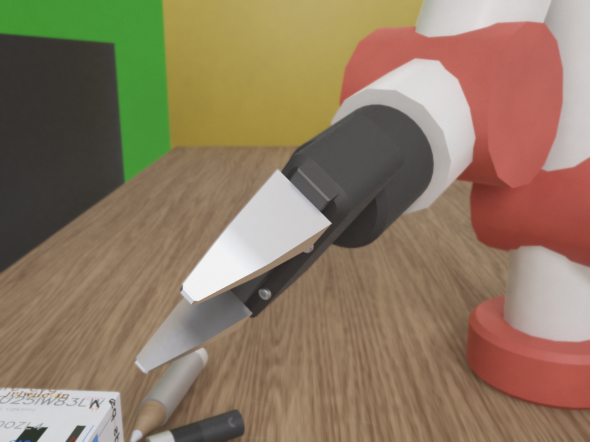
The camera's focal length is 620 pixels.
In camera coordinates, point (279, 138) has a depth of 57 inches.
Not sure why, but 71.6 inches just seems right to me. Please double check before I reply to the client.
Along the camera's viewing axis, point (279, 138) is 57 inches out.
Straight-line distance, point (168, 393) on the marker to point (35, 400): 5.2 inches.
